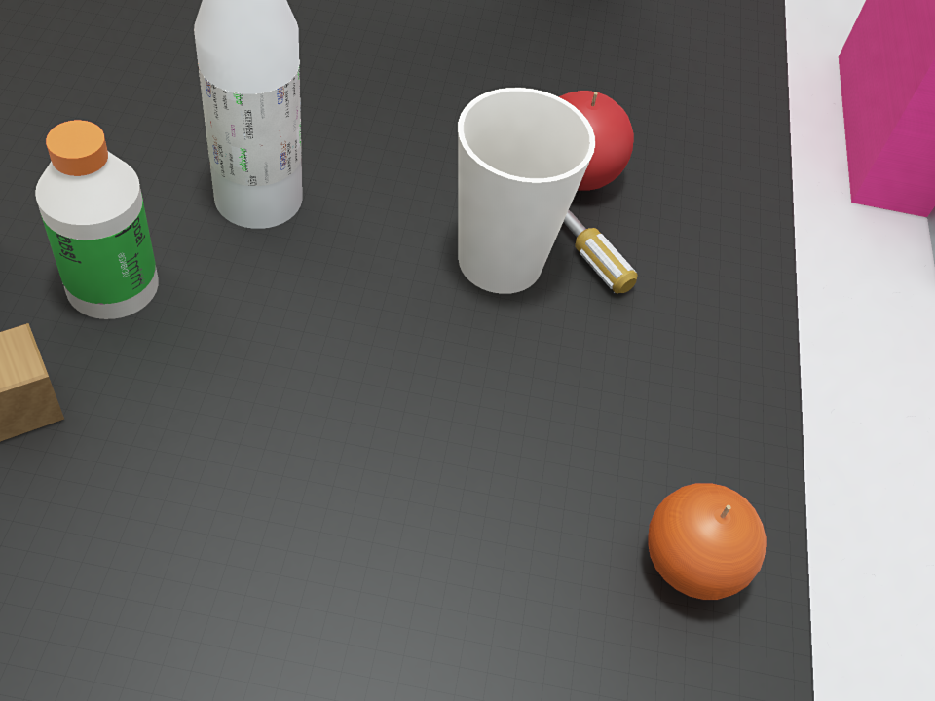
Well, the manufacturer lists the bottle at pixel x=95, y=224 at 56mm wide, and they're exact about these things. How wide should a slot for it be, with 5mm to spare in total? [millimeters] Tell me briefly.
It works out to 61mm.
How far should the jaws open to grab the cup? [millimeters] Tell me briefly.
72mm
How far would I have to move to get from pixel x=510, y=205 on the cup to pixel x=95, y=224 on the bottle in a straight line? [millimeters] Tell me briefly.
I get 236mm.
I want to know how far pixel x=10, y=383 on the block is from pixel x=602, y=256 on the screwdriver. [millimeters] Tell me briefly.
It comes to 373mm.
